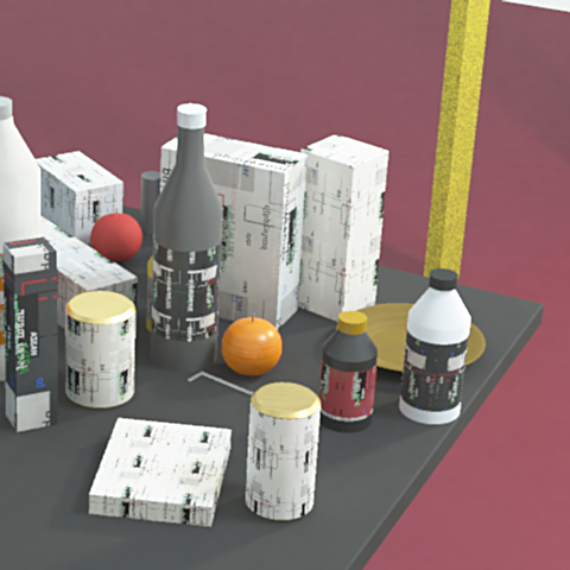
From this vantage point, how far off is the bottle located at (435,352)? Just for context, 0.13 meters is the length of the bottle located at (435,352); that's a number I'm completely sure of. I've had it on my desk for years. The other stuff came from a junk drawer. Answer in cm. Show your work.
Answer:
Actual size = 13.0 cm (as stated)
Opposite edges: (427, 423), (444, 268)
Size in the image = sqrt((444 - 427)^2 + (423 - 268)^2) = 156 px
Focal length: about 1660 px
Depth = focal length * actual size / size in the image = 1660 * 13.0 / 156 = 138.3 cm
